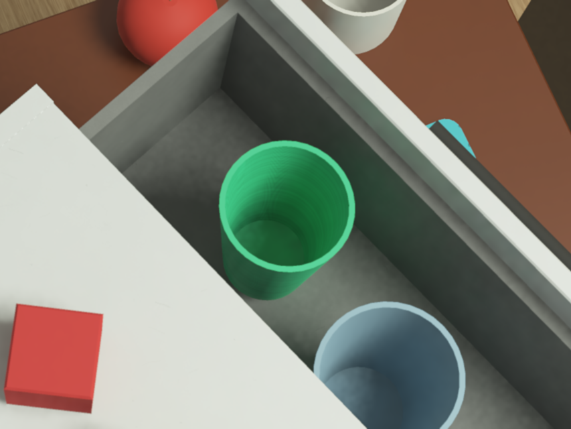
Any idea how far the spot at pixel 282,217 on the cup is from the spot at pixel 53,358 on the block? ~261 millimetres
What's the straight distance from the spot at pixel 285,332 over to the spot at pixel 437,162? ~172 millimetres
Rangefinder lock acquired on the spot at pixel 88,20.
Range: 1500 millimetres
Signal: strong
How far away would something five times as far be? 7500 millimetres
